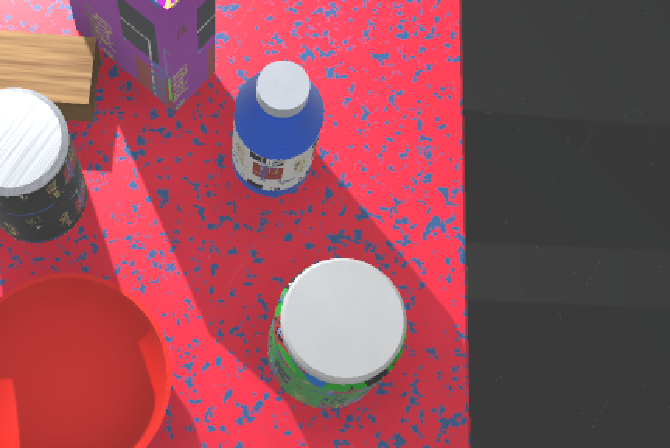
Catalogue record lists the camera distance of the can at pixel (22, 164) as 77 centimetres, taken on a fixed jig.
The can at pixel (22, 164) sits 77 centimetres from the camera.
